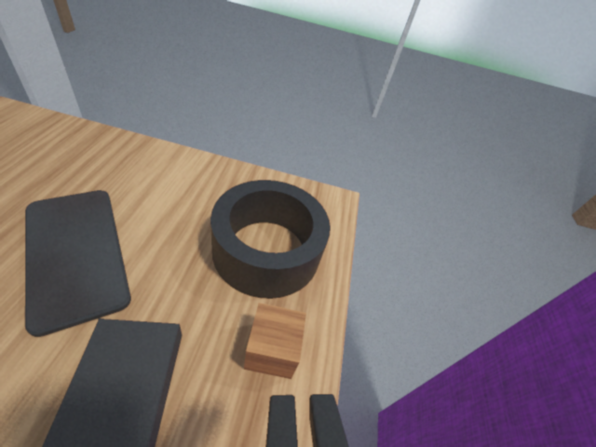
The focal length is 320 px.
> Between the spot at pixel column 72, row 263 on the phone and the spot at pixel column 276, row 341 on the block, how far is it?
187 mm
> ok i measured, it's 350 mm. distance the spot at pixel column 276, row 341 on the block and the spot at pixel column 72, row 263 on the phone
350 mm
